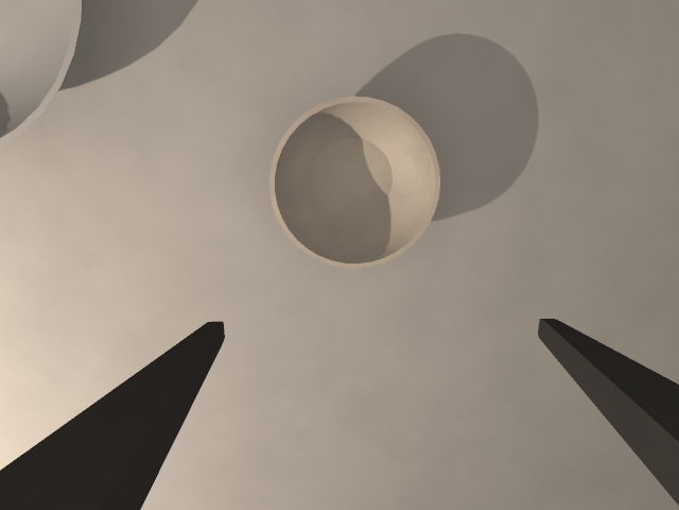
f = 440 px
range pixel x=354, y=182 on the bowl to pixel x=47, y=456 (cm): 23.5
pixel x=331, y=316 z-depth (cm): 31.3
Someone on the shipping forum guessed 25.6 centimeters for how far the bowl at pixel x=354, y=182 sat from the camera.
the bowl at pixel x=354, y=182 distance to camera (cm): 28.2
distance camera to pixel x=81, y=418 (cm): 7.4
